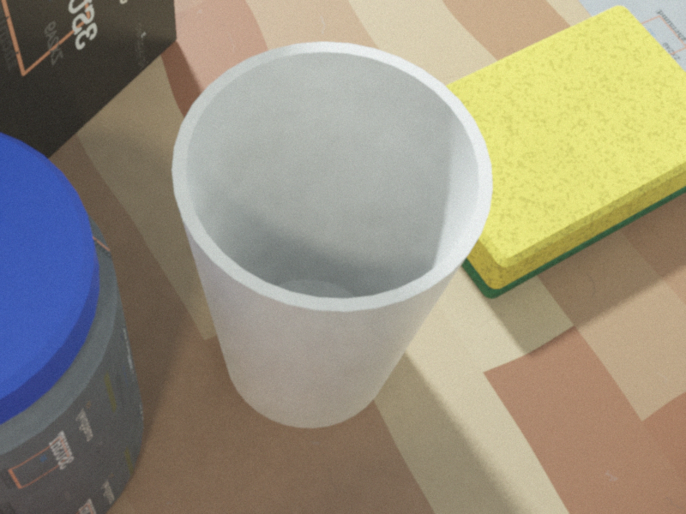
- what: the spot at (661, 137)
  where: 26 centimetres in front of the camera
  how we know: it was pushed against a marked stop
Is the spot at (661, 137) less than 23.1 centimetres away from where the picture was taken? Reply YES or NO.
NO.
